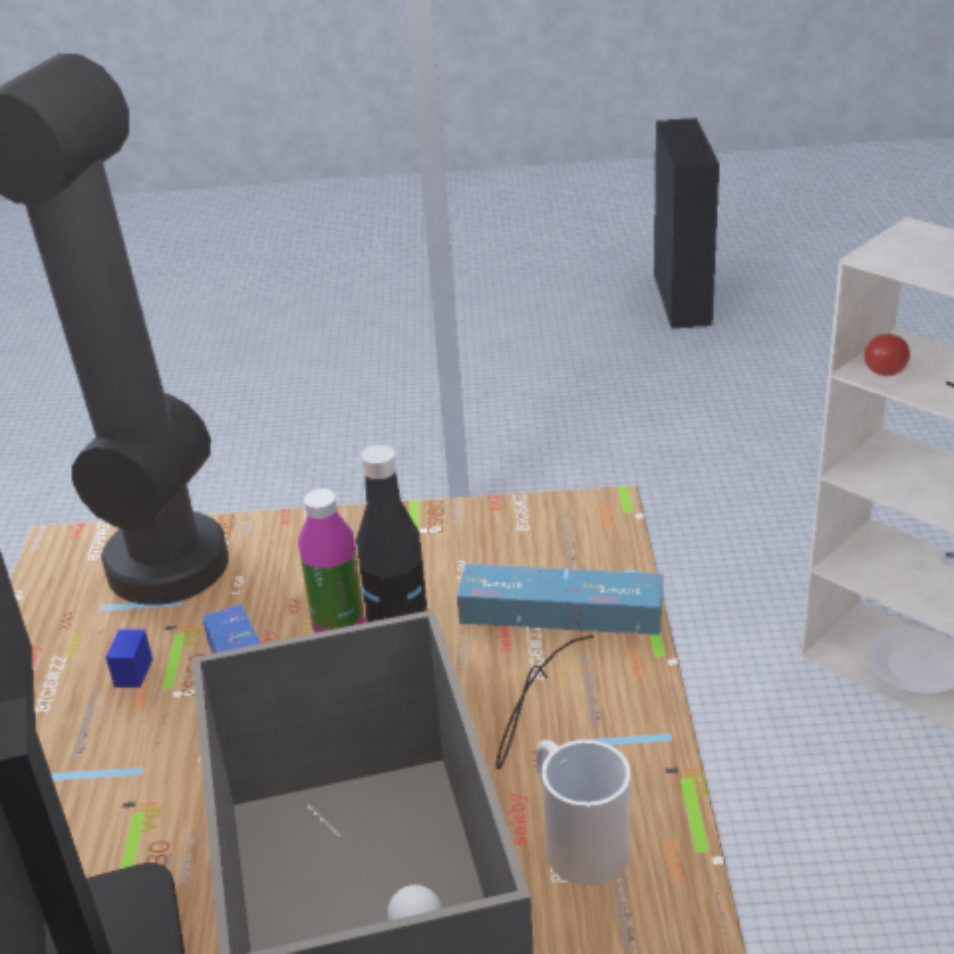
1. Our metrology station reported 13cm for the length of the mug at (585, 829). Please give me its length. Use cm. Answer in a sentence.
It's 13cm.
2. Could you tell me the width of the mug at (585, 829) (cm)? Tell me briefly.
7.4cm
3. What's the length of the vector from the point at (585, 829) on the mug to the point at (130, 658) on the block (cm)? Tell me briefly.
55.8cm
